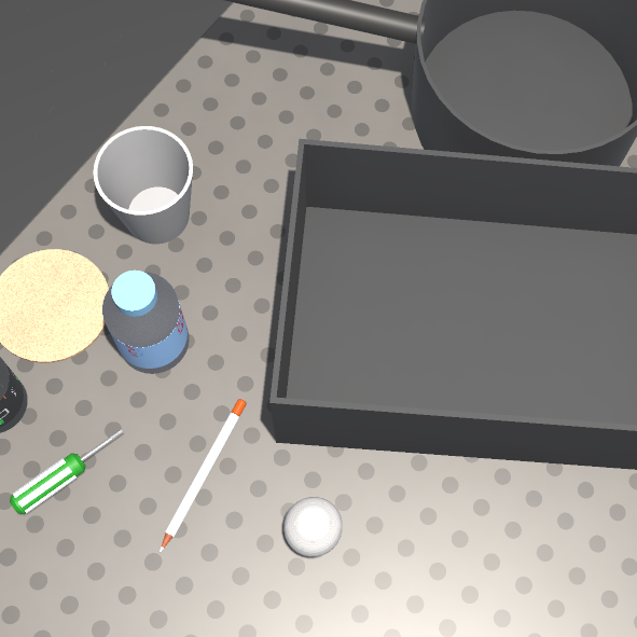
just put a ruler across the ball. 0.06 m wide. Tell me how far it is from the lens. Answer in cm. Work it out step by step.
Physical size ≈ 6.0 cm (given)
Edges: (284, 527), (342, 527)
Apparent size = 342 − 284 = 58 px
Focal length ≈ 1290 px
Distance from the camera = focal length × physical size ÷ apparent size = 1290 × 6.0 ÷ 58 = 133.4 cm
